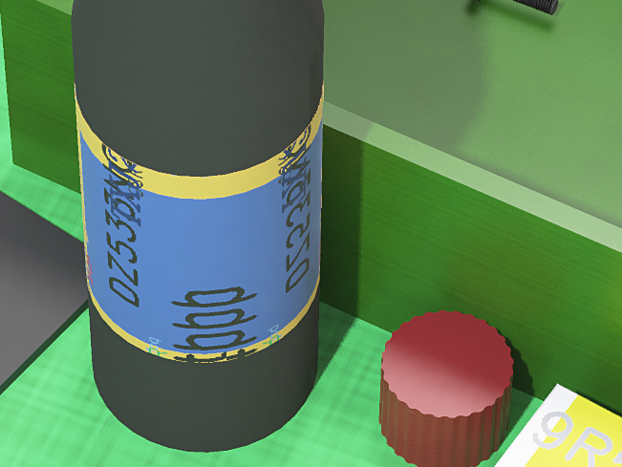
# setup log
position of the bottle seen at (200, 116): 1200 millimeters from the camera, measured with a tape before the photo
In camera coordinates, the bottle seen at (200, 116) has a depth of 1200 millimeters.
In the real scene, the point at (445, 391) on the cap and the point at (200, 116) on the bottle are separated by 176 millimeters, point to point.
